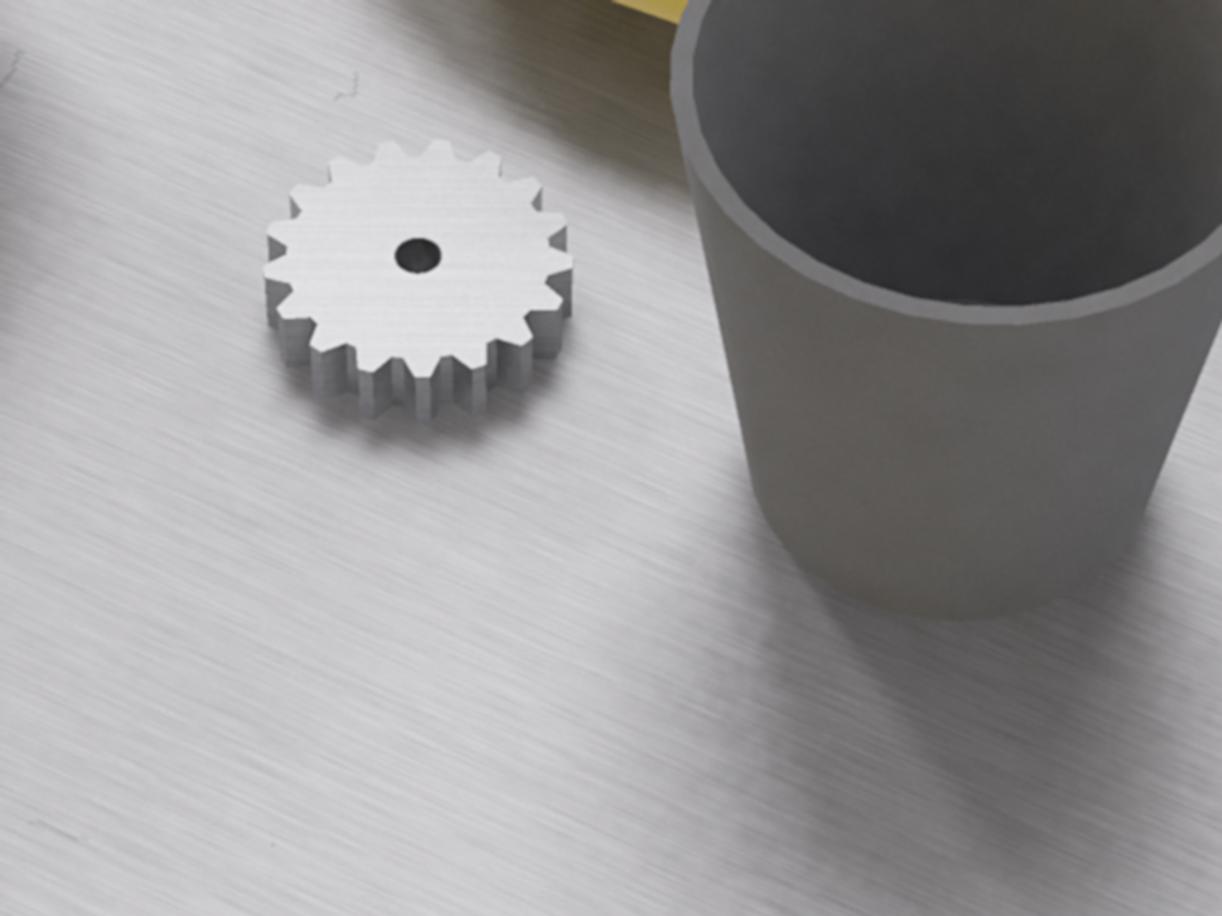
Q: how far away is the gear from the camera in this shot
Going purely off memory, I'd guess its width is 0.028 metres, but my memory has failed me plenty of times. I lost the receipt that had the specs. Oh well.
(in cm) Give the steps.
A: Real size ≈ 4.6 cm
Endpoints: (266, 288), (571, 277)
Apparent size = sqrt((571 - 266)^2 + (288 - 277)^2) = 305 px
Focal length ≈ 5670 px
Distance from the camera = focal length * real size / apparent size = 5670 * 4.6 / 305 = 85.5 cm
